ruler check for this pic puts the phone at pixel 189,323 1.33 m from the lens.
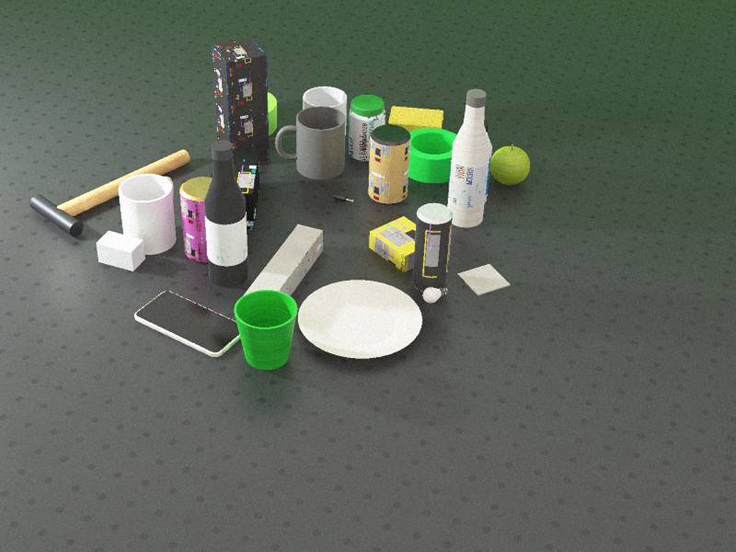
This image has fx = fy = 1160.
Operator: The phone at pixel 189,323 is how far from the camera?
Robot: According to the information above, 1.33 m.
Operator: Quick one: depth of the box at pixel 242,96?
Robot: The depth is 1.55 m.
